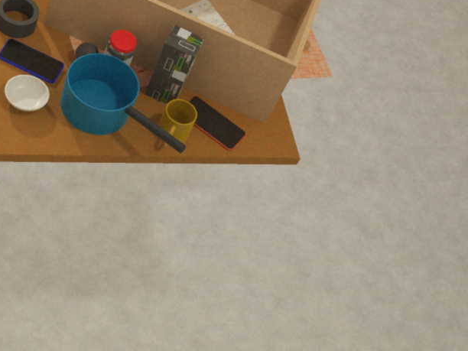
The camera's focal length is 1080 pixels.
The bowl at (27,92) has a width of 0.1 m.
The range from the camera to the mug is 2.59 m.
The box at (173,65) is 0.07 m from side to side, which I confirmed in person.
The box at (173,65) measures 0.07 m across.
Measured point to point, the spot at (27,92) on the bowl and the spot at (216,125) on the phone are 0.42 m apart.
